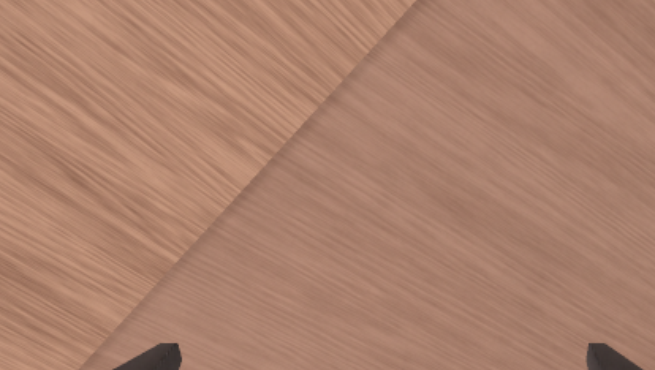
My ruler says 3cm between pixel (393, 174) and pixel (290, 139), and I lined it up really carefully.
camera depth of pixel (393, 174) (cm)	19
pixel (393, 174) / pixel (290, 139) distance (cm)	3
